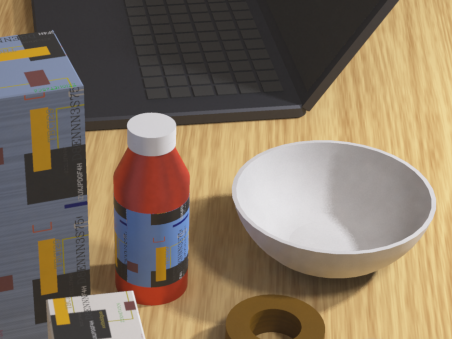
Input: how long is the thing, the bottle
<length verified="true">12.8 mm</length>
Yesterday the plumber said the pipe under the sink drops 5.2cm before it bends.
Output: That 12.8 mm doesn't fit this picture. I'd estimate 12.8cm.
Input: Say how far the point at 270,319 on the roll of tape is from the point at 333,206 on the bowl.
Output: It's about 13.9cm.
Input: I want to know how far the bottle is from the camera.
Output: Estimated at 78cm.
